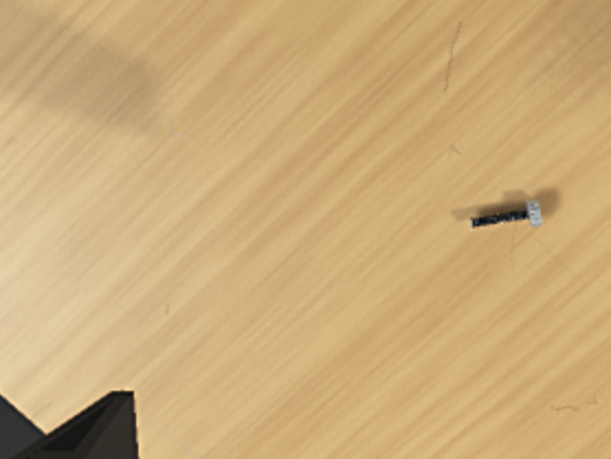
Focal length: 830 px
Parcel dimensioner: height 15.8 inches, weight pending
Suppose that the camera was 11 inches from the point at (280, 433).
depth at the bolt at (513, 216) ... 9.6 inches
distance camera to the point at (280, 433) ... 11 inches
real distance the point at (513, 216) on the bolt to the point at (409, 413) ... 3 inches
